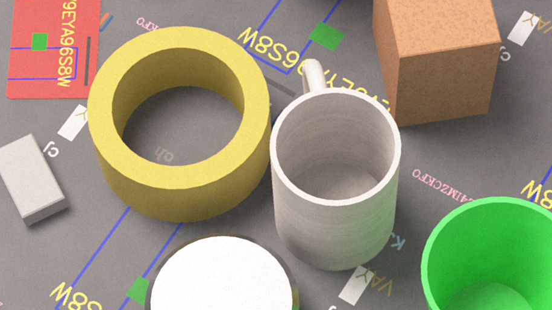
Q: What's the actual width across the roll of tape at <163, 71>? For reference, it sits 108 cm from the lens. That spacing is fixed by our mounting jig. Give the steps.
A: Depth ≈ 108.0 cm, as given
Edge pixels: (90, 131), (270, 118)
Size in the image = √((270 − 90)² + (131 − 118)²) = 180 px
Focal length ≈ 1620 px
Real size = depth × size in the image / focal length = 108.0 × 180 / 1620 = 12.0 cm
